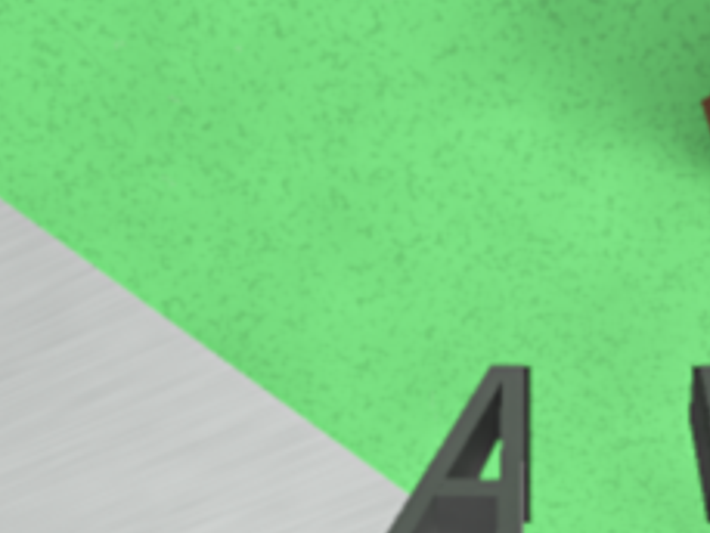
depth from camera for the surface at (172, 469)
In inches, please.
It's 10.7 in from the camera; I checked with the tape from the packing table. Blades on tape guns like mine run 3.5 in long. 10.7 in.
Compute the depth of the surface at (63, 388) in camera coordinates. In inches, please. 10.4 in.
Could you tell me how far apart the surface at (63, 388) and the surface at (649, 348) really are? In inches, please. 4.7 in.
